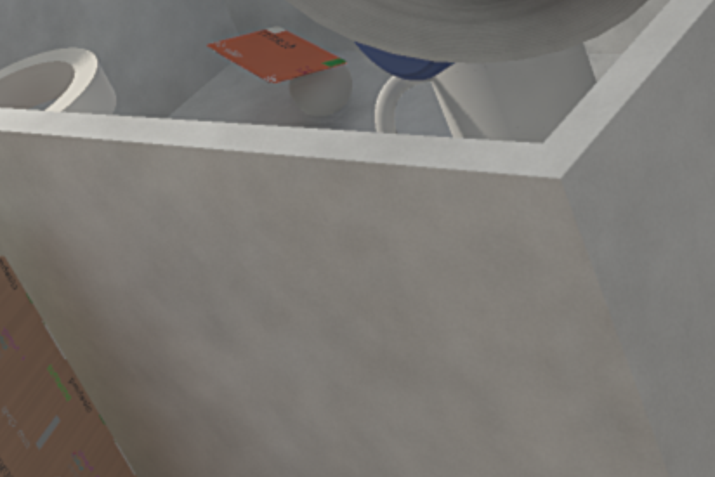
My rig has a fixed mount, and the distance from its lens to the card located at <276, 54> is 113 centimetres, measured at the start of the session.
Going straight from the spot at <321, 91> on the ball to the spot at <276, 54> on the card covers 5 centimetres.
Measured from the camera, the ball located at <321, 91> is 111 centimetres away.
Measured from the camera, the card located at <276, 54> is 113 centimetres away.
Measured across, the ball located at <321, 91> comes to 5 centimetres.
